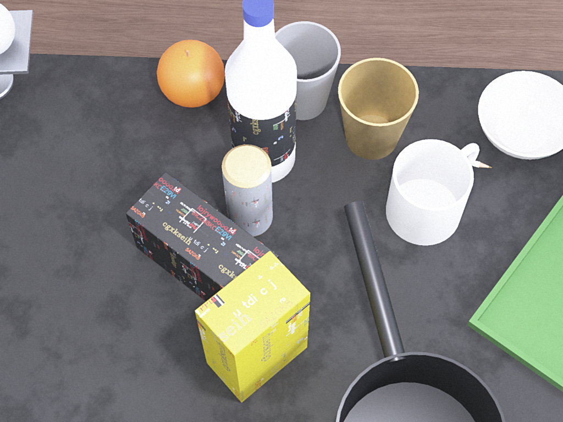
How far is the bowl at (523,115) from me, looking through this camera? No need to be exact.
127 centimeters
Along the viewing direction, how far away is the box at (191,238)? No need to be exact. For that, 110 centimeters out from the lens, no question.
110 centimeters
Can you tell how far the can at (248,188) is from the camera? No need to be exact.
109 centimeters
